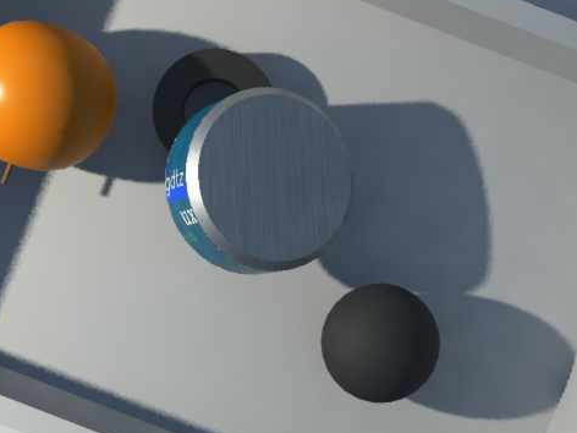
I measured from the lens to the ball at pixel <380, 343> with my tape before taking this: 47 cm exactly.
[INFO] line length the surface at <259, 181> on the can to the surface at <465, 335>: 11.2 cm
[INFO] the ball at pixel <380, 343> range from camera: 47 cm
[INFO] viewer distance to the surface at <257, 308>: 51.3 cm
